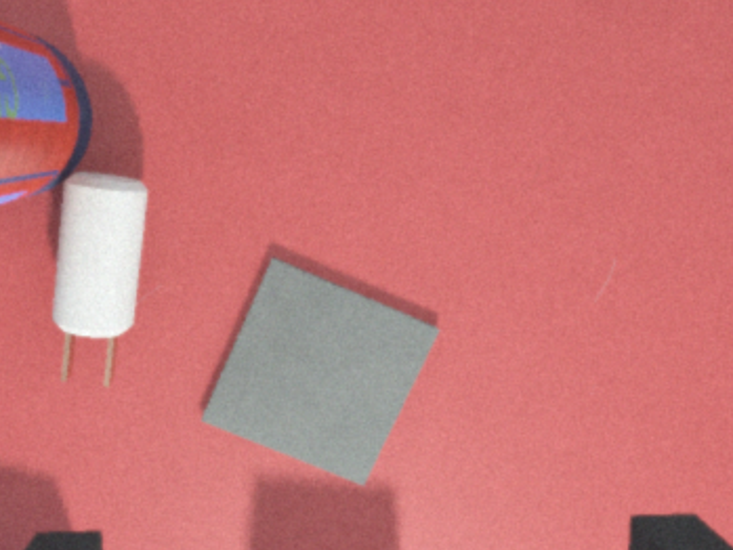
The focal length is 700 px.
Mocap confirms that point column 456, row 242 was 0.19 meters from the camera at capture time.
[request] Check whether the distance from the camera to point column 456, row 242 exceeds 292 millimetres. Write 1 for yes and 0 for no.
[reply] 0
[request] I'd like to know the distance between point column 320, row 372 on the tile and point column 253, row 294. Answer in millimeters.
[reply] 28 millimetres
